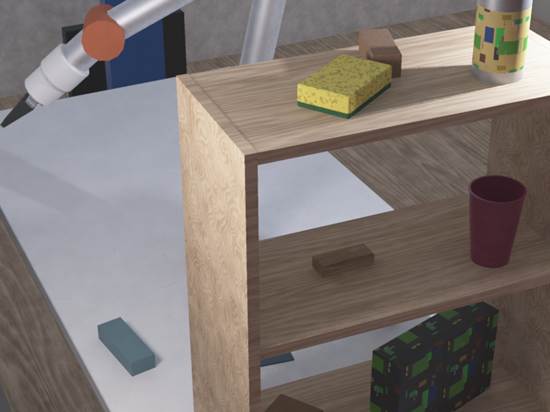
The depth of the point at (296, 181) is 2.4 meters.
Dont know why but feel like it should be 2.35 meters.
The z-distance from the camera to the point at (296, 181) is 2.4 meters.
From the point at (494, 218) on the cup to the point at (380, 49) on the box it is 0.28 meters.
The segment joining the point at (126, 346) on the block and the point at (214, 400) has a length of 0.3 meters.
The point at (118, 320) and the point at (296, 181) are 0.63 meters apart.
